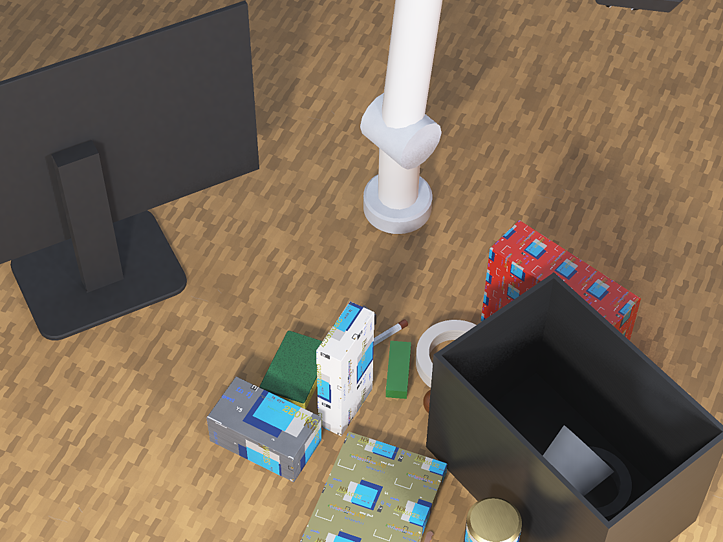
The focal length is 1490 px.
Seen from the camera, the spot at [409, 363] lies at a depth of 2.05 meters.
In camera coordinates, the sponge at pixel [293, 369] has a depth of 2.01 meters.
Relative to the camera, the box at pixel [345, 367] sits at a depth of 1.87 meters.
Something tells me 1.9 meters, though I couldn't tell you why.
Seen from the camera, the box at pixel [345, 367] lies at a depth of 1.87 meters.
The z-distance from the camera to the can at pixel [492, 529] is 1.77 meters.
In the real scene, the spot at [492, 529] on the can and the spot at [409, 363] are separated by 0.35 meters, point to point.
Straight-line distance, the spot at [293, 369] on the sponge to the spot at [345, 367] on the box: 0.16 meters.
